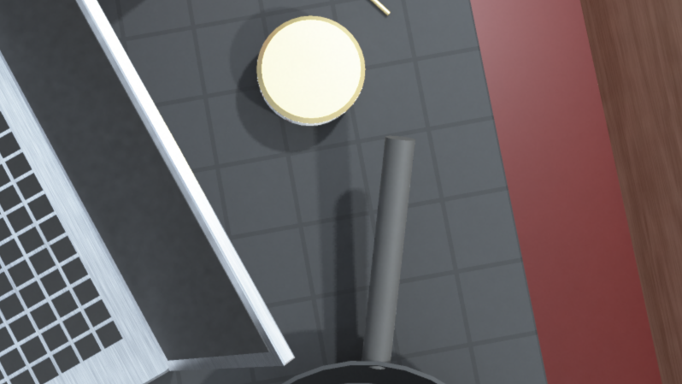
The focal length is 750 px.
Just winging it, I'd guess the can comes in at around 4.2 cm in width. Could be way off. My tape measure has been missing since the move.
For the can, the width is 8.5 cm.
